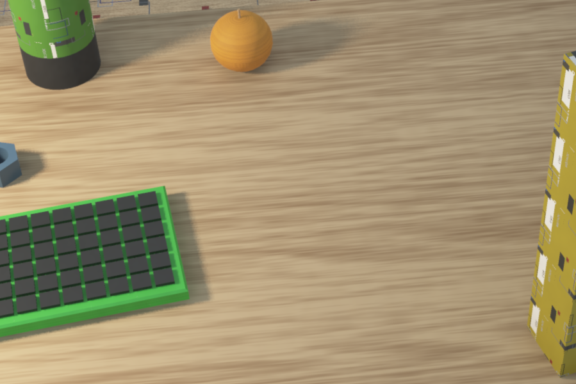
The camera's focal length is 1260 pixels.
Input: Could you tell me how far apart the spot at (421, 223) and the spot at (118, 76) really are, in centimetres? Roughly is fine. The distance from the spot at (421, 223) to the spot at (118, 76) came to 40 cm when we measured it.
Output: 40 cm
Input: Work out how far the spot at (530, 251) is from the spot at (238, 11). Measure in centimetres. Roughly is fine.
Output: 41 cm
